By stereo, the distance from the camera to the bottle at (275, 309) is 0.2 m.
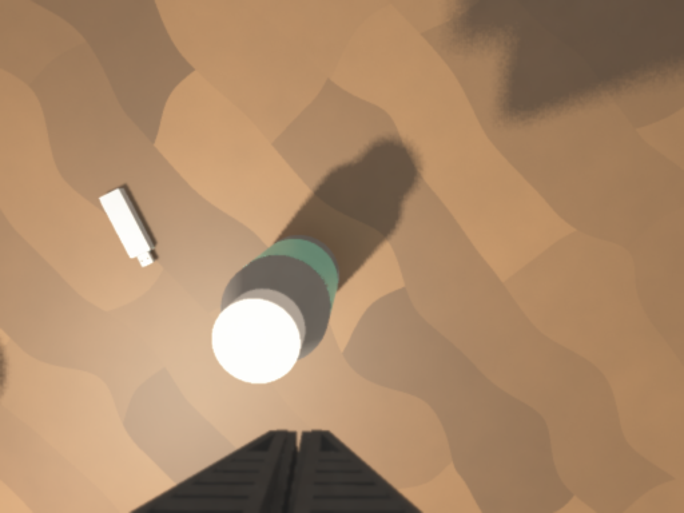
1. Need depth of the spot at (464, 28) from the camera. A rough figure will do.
around 0.3 m
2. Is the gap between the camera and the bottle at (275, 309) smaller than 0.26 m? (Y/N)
Y
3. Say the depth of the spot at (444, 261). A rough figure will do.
around 0.33 m
